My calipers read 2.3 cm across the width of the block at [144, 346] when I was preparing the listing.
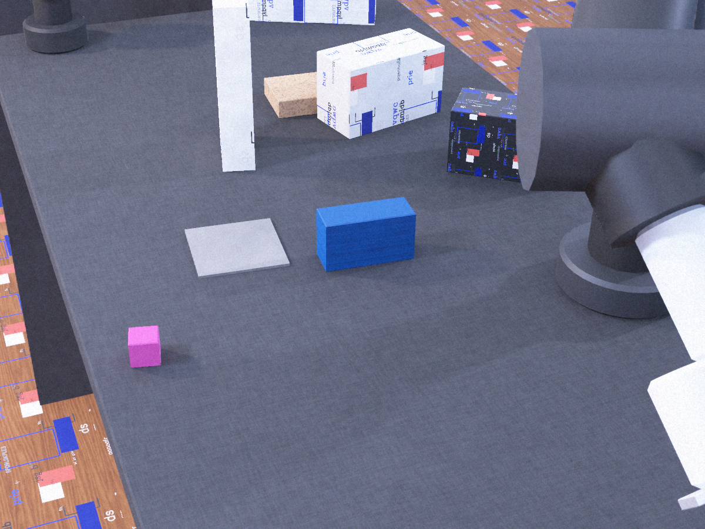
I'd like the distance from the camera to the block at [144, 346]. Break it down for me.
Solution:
Actual size ≈ 2.3 cm (from the question)
Opposite edges: (128, 347), (160, 345)
Size in the image = √((160 - 128)² + (347 - 345)²) = 32 px
Focal length ≈ 1090 px
Distance = focal length × actual size / size in the image = 1090 × 2.3 / 32 = 78.3 cm
